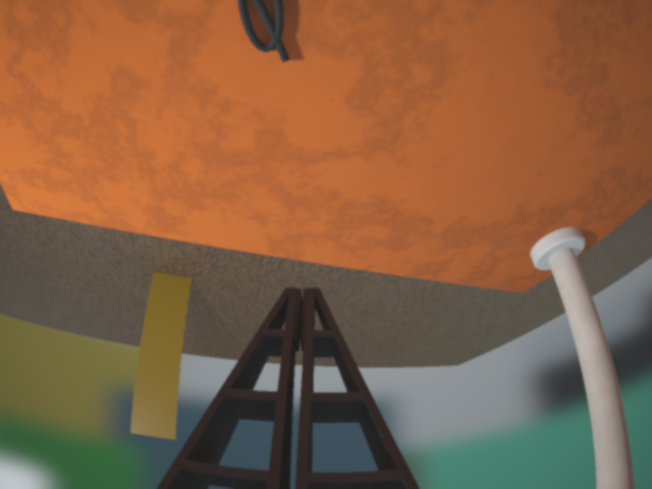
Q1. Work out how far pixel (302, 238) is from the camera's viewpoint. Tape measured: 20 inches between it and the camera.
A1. 20 inches

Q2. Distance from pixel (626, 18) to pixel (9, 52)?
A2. Roughly 25.5 inches

